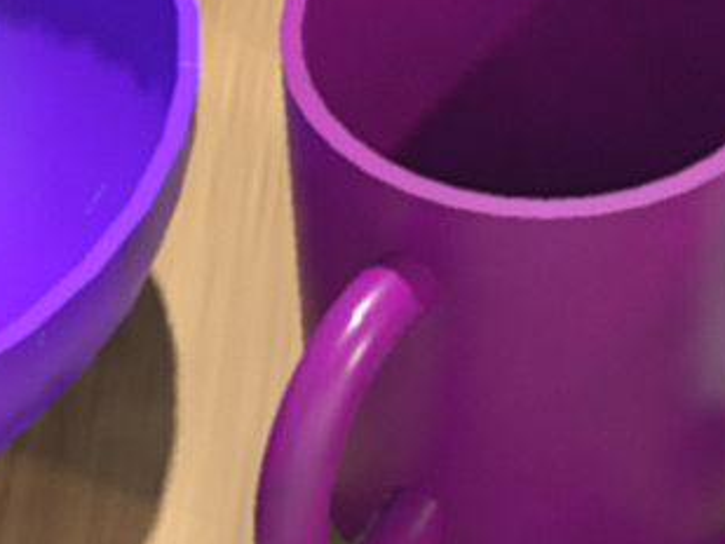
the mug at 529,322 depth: 37.9 centimeters.
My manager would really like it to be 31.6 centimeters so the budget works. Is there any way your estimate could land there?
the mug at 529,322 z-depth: 37.9 centimeters.
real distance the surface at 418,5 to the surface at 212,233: 8 centimeters.
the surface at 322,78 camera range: 41.1 centimeters.
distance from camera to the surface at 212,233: 48.8 centimeters.
